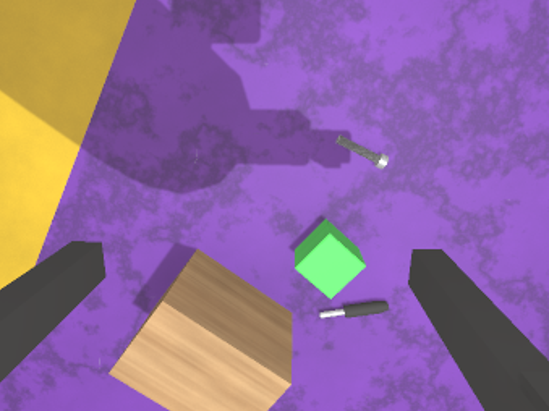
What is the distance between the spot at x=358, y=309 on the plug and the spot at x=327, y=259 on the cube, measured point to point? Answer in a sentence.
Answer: I get 5.9 cm.
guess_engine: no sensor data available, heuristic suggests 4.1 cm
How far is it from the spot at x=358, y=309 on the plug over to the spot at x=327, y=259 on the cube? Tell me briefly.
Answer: About 5.9 cm, straight-line.
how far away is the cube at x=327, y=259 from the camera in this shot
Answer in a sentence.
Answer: The camera is 23.3 cm from the cube at x=327, y=259.
